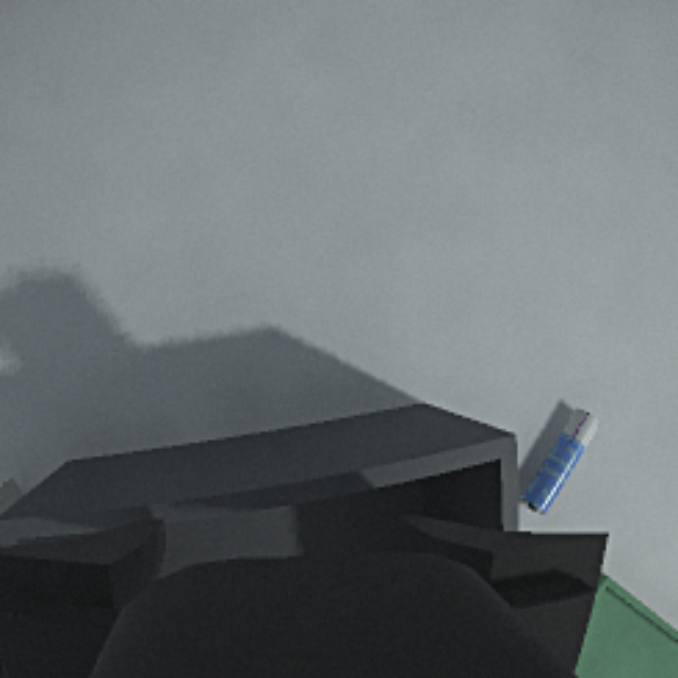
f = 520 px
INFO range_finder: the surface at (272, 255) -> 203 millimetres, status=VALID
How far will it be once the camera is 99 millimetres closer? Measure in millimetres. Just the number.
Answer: 104
